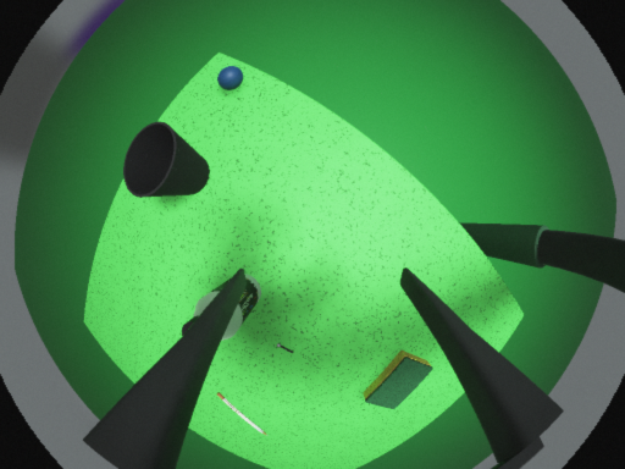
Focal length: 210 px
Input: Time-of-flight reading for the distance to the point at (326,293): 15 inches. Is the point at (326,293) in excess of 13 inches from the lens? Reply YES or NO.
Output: YES
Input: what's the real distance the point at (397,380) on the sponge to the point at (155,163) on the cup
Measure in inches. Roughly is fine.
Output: 25 inches
